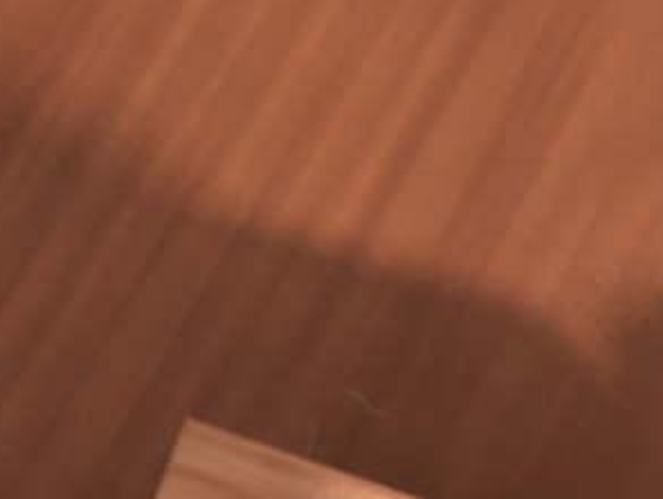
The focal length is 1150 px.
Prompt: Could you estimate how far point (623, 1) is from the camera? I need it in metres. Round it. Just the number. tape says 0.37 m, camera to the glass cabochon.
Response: 0.15

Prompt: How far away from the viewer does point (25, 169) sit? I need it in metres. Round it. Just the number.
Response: 0.16

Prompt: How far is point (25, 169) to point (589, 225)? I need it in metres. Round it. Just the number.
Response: 0.08

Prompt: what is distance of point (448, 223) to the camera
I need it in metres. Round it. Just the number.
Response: 0.15

